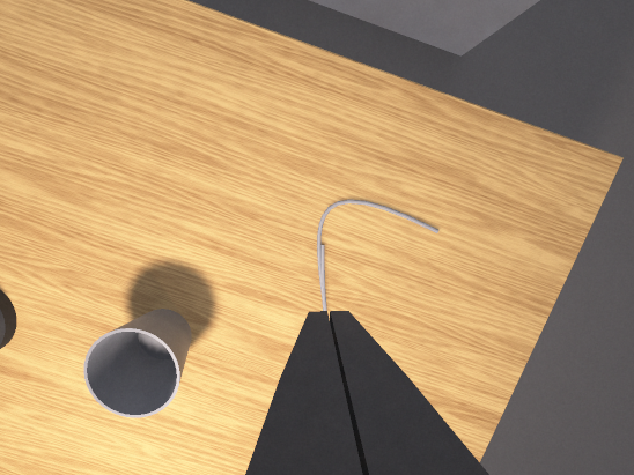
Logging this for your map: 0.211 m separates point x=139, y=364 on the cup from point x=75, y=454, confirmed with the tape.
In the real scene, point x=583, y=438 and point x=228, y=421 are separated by 1.799 m, point to point.
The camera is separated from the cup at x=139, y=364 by 0.513 m.
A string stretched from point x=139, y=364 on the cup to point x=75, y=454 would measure 0.211 m.
